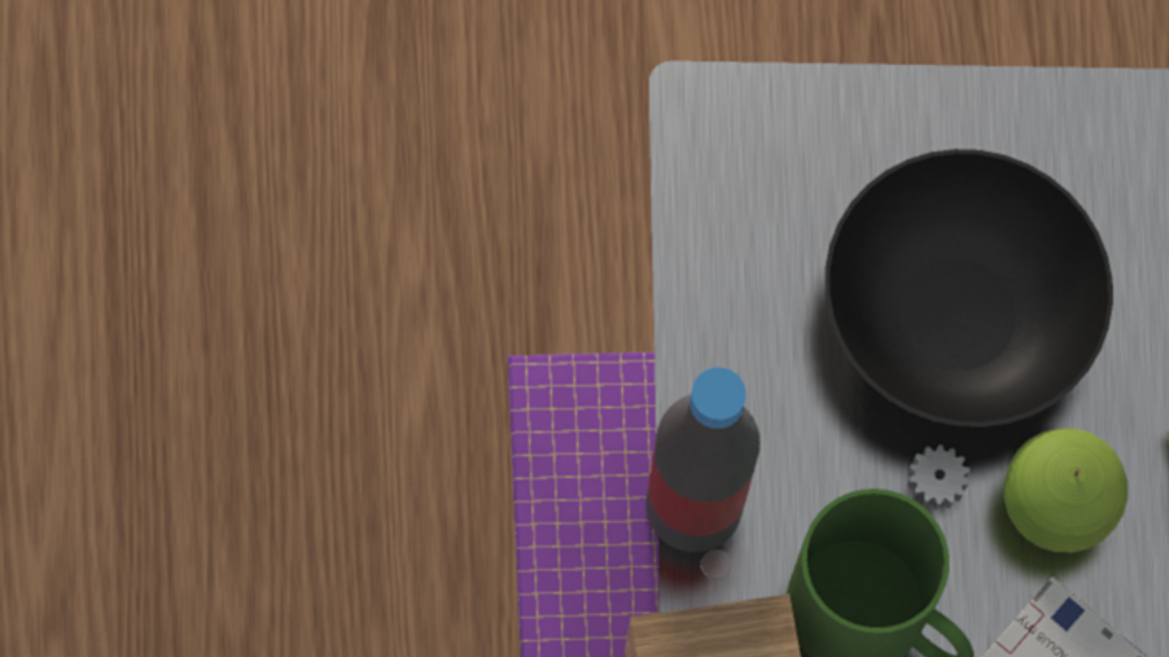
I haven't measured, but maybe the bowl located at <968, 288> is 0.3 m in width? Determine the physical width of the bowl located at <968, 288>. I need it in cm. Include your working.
Depth ≈ 204.4 cm
Opposite edges: (824, 287), (1112, 287)
Span in pixels = 1112 − 824 = 288 px
Focal length ≈ 3310 px
Physical span = depth × span in pixels / focal length = 204.4 × 288 / 3310 = 17.8 cm
